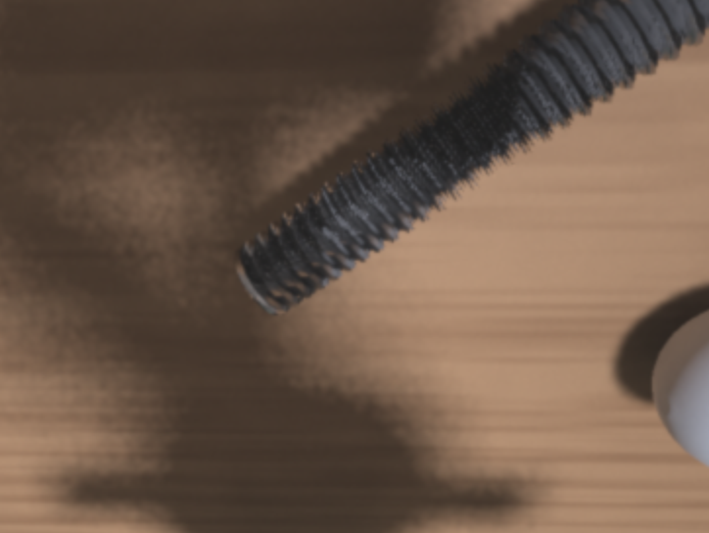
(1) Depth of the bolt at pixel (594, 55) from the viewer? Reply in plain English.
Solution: Somewhere near 0.072 m.
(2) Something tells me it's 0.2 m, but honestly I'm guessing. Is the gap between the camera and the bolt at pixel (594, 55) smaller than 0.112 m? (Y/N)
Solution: Y.
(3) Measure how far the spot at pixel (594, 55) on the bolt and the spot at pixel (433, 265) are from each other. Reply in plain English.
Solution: It comes to 0.042 m.
